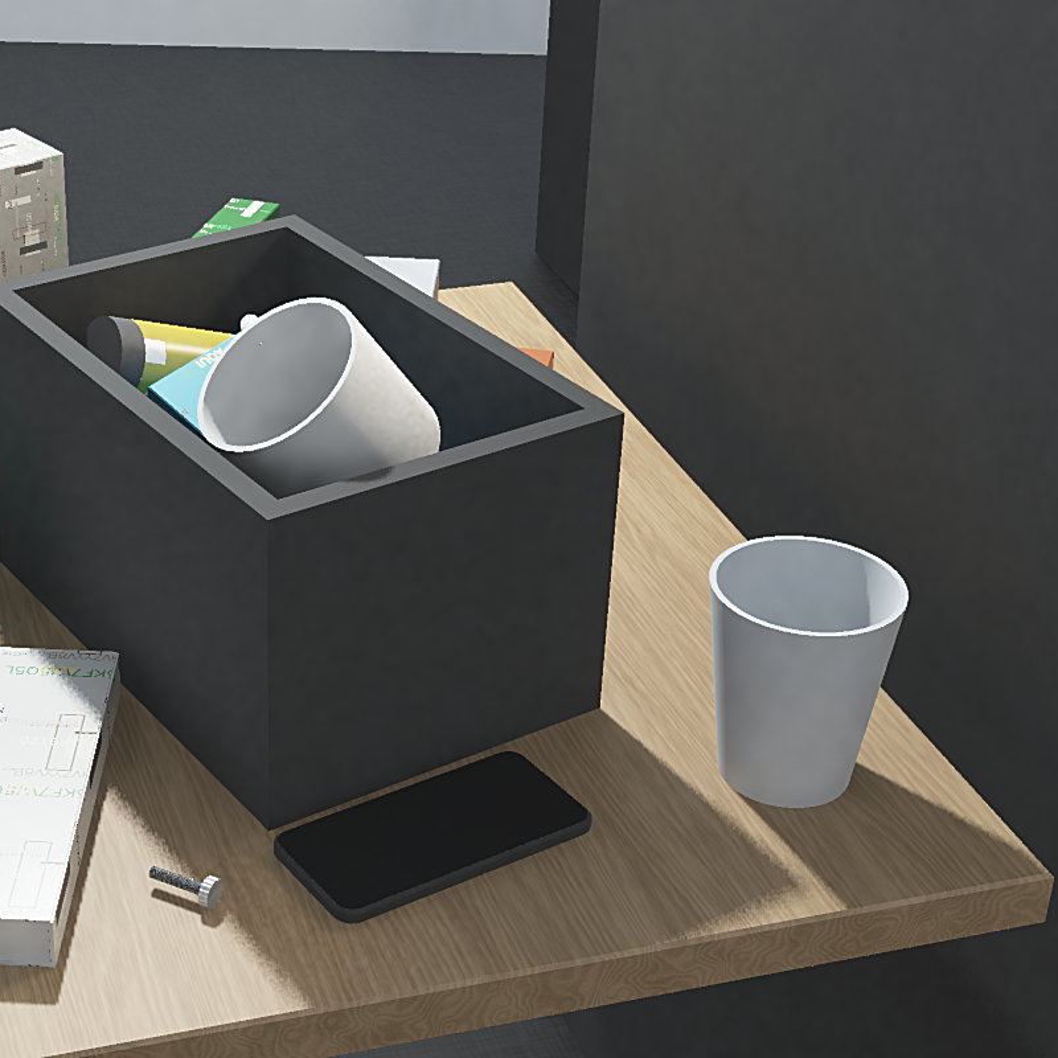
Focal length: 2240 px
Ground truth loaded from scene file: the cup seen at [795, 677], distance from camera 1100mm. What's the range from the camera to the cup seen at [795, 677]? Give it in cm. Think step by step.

Depth ≈ 110.0 cm (given)
No estimate is needed, so the answer is 110.0 cm.
